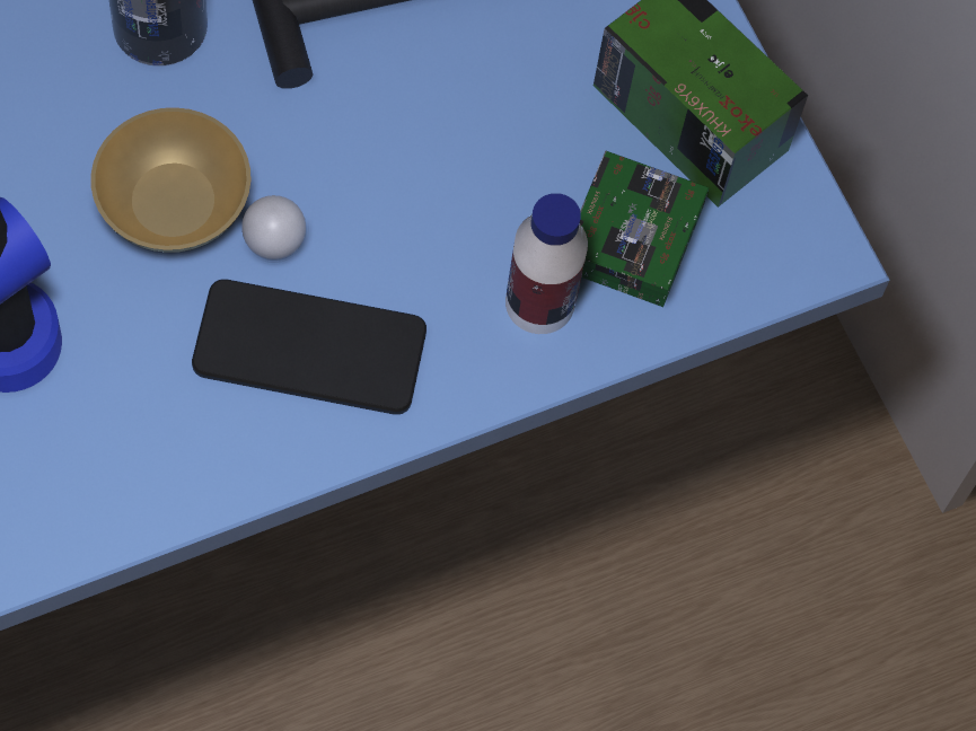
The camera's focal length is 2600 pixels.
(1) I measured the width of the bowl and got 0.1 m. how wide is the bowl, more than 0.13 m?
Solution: no
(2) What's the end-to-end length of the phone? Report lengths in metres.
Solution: 0.14 m
